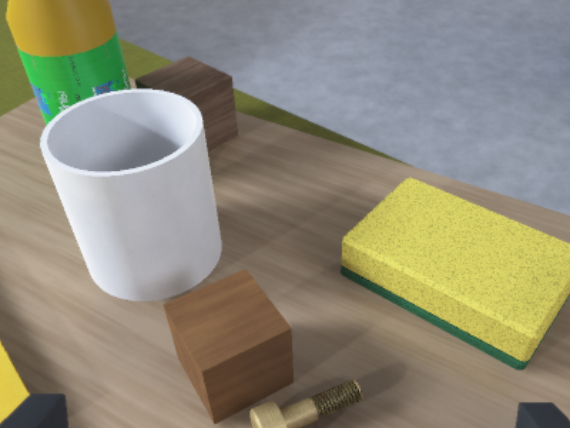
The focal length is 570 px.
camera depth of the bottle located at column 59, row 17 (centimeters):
30
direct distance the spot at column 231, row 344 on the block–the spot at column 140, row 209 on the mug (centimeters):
8
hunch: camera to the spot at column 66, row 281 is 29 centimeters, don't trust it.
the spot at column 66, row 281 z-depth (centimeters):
30
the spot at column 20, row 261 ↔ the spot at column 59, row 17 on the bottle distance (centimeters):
13
